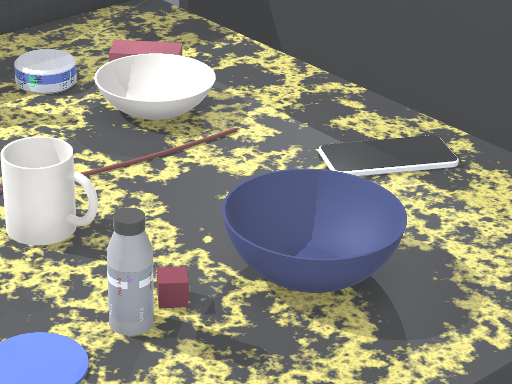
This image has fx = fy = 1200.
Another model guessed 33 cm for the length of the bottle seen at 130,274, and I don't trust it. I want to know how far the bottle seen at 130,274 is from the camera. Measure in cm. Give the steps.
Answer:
Physical size ≈ 12.6 cm
Edge pixels: (129, 207), (131, 335)
Size in the image = √((131 - 129)² + (335 - 207)²) = 128 px
Distance = focal length · physical size / size in the image = 1200 · 12.6 / 128 = 118.1 cm
